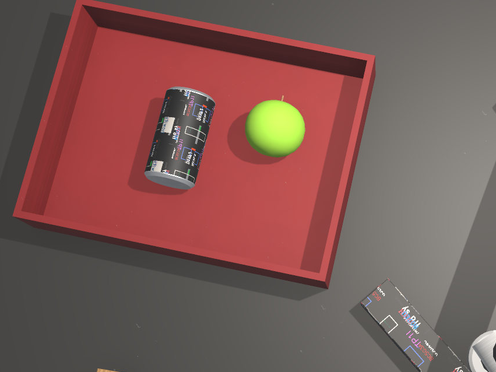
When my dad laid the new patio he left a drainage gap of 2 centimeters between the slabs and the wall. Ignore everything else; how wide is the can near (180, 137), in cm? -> Looks like 6.4 centimeters.
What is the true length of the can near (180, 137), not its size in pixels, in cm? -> Approximately 12.9 centimeters.
